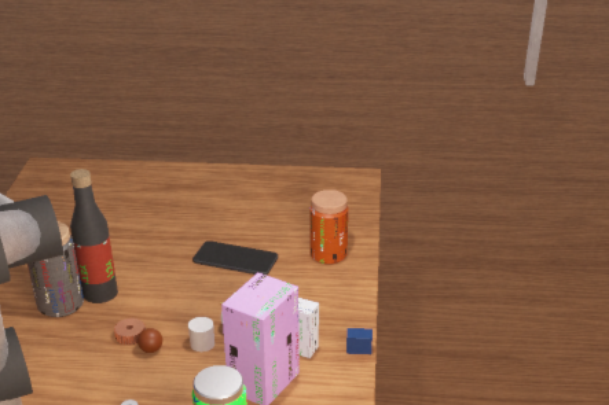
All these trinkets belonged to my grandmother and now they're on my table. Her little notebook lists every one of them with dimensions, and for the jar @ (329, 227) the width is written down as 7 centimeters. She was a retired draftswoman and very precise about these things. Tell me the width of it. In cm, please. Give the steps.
Actual size ≈ 7.0 cm, as given
No estimate is needed, so the answer is 7.0 cm.
